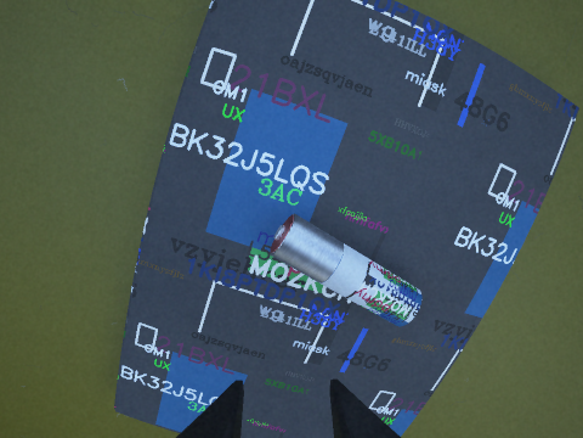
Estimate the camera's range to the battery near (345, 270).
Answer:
I'd estimate 11.3 cm.
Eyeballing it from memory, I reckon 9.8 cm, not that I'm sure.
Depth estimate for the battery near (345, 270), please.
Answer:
About 11.3 cm from the camera.
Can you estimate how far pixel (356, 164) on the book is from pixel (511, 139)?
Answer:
Just about 5.5 cm.
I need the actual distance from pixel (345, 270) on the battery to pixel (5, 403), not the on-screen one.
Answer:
21.2 cm or so.
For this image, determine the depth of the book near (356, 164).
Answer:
The camera is 11.7 cm from the book near (356, 164).
